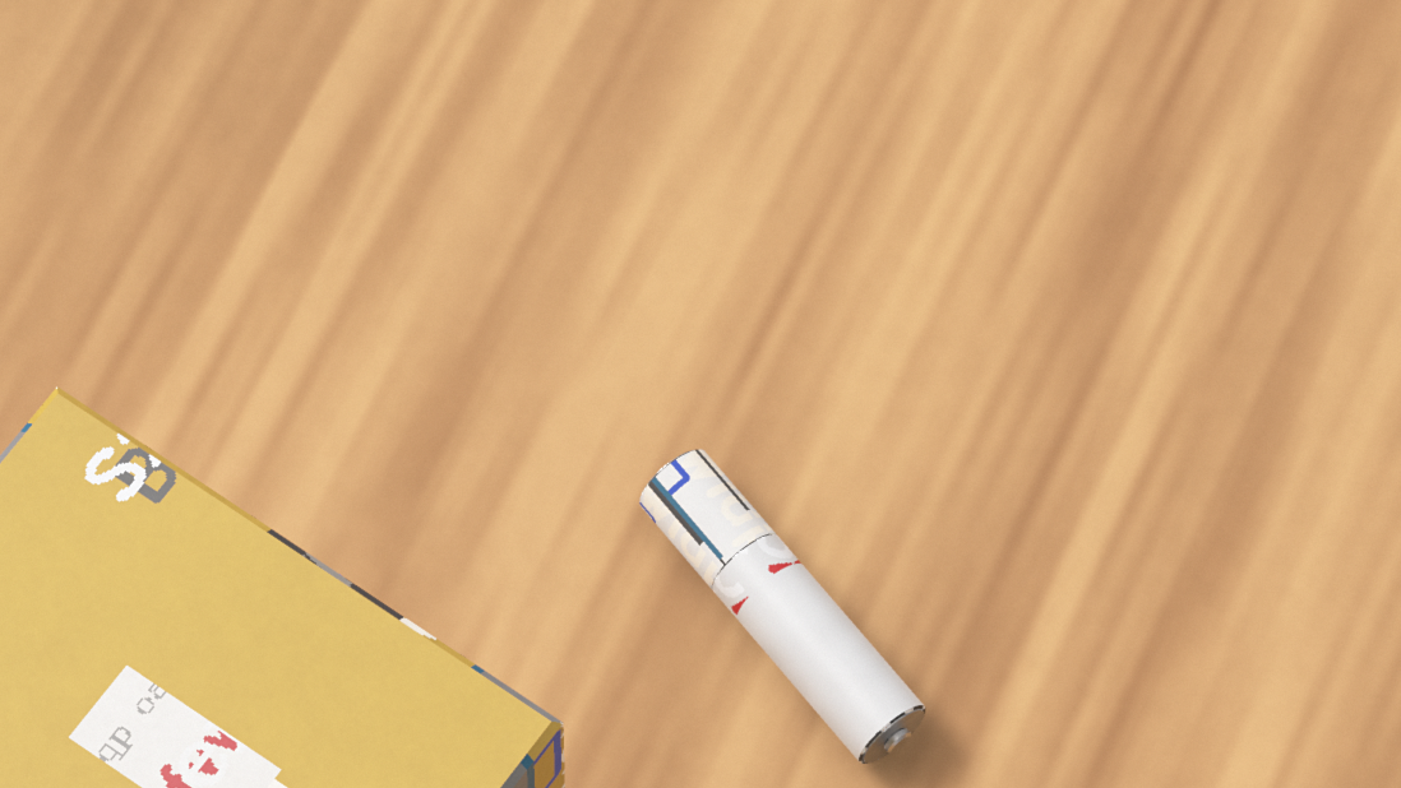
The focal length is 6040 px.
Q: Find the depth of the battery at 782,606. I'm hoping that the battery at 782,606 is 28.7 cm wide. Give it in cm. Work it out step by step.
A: Actual size ≈ 1.0 cm
Edge pixels: (751, 634), (815, 579)
Apparent size = √((815 − 751)² + (634 − 579)²) = 84 px
Depth = focal length × actual size / apparent size = 6040 × 1.0 / 84 = 71.9 cm
